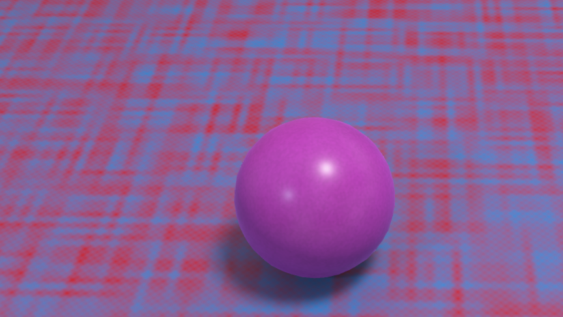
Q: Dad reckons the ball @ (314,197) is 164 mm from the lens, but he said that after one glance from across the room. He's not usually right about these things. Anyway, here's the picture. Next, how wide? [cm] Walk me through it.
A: Distance from the camera ≈ 22.1 cm
Opposite edges: (234, 197), (394, 197)
Size in the image = 394 - 234 = 160 px
Focal length ≈ 920 px
Physical size = distance from the camera · size in the image / focal length = 22.1 · 160 / 920 = 3.8 cm
